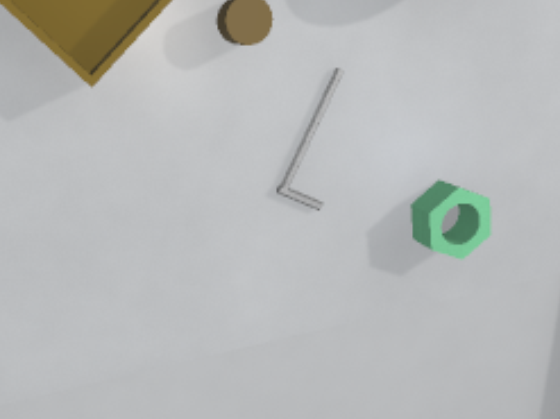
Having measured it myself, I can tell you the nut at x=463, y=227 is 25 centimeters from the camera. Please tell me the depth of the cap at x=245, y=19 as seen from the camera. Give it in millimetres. ~195 mm
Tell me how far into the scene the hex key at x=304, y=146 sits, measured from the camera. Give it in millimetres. ~222 mm
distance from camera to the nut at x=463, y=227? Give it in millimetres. 250 mm
